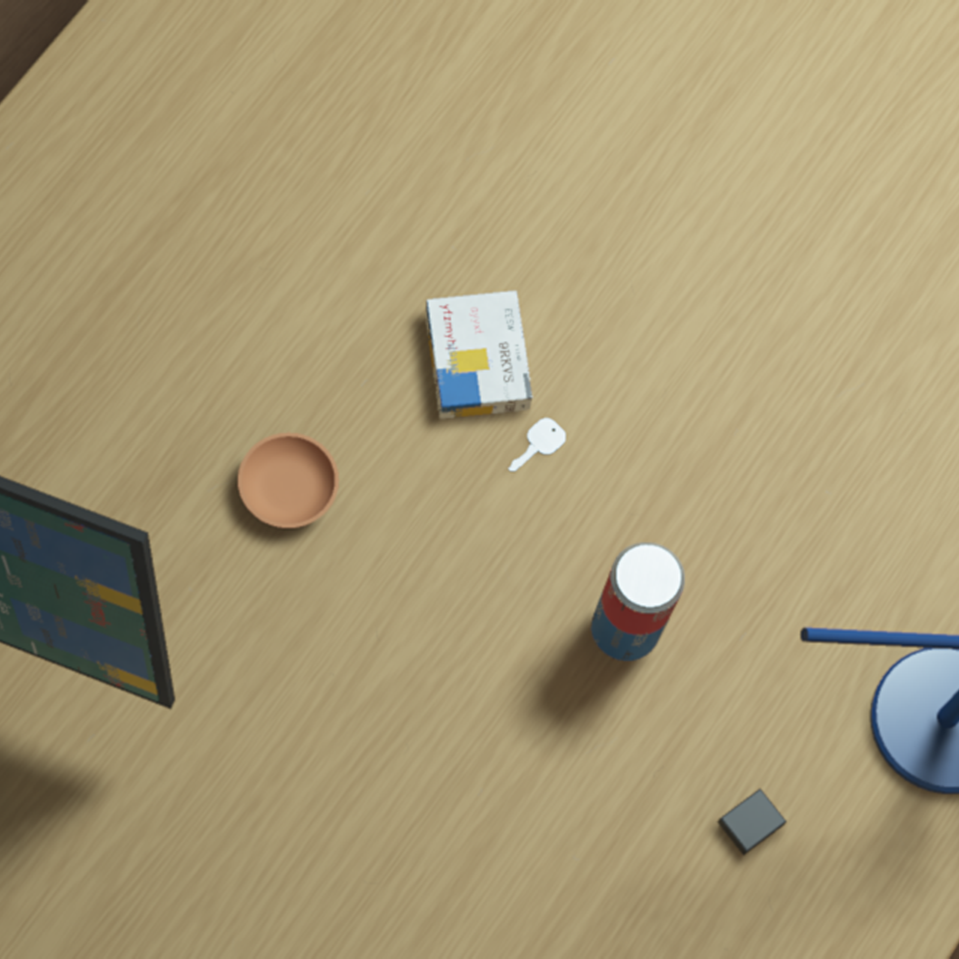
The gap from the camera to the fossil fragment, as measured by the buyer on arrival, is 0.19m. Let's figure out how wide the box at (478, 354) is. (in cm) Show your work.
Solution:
Depth ≈ 199.1 cm
Edge pixels: (431, 361), (523, 348)
Size in the image = √((523 − 431)² + (361 − 348)²) = 93 px
Focal length ≈ 2560 px
Physical size = depth × size in the image ÷ focal length = 199.1 × 93 ÷ 2560 = 7.2 cm
